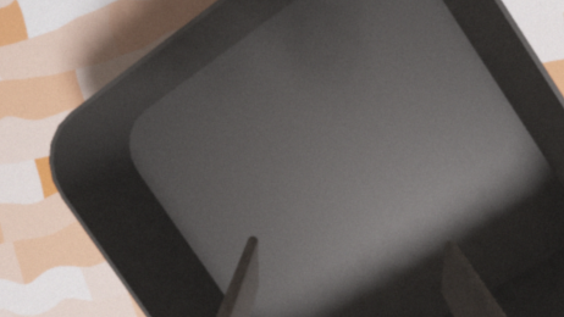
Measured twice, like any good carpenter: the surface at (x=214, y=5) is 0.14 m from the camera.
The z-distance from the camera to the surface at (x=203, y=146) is 0.2 m.
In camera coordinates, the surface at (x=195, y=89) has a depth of 0.2 m.
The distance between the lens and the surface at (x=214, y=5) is 0.14 m.
